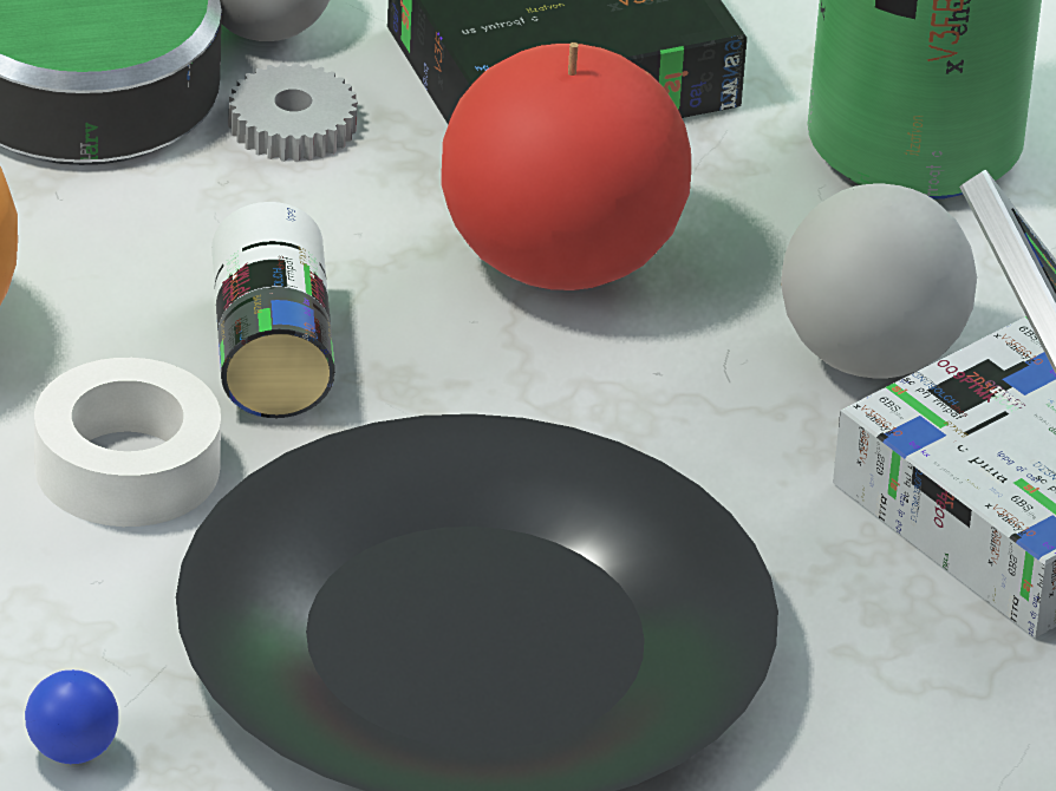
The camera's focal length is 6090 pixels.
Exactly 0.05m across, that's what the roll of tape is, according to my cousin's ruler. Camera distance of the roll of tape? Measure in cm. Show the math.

Actual span = 5.0 cm (your figure)
Edge pixels: (34, 442), (220, 442)
Apparent span = 220 - 34 = 186 px
Depth = focal length * actual span / apparent span = 6090 * 5.0 / 186 = 163.7 cm
